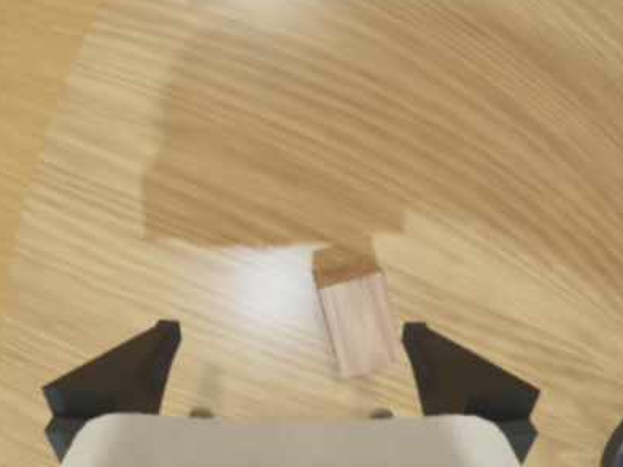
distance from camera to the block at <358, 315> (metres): 0.182
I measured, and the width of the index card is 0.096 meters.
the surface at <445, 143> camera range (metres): 0.21
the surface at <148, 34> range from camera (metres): 0.185
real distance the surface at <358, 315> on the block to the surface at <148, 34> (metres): 0.178
